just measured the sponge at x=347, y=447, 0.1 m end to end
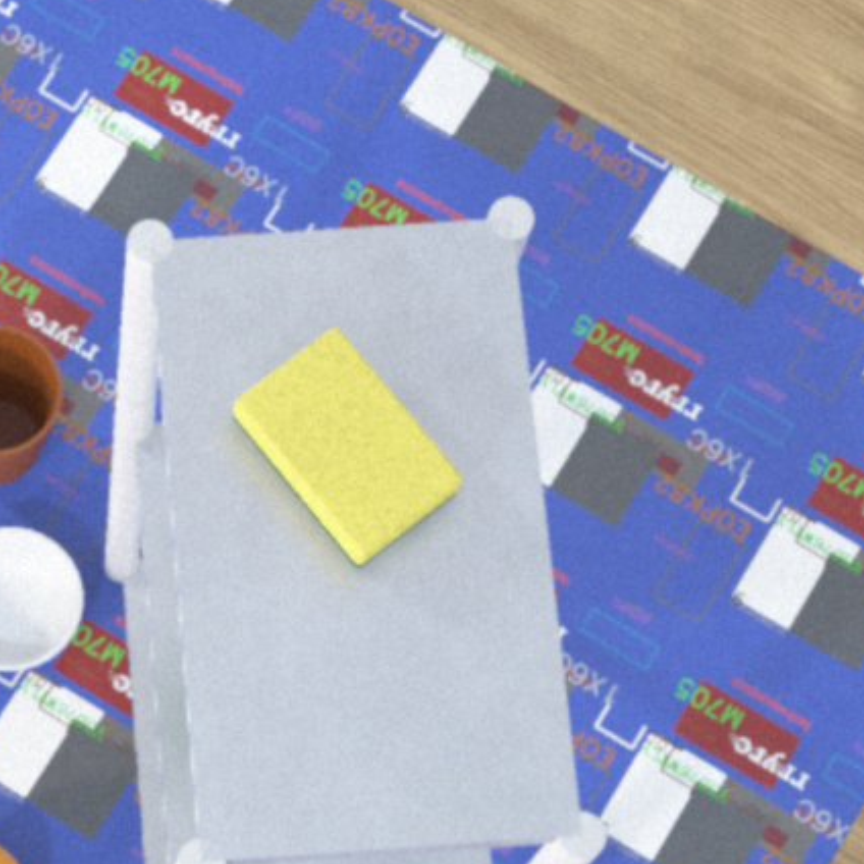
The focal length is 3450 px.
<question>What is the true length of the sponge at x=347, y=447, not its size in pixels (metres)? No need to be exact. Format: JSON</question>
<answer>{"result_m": 0.1}</answer>
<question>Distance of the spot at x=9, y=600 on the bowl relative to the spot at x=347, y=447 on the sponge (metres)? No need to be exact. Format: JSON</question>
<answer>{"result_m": 0.7}</answer>
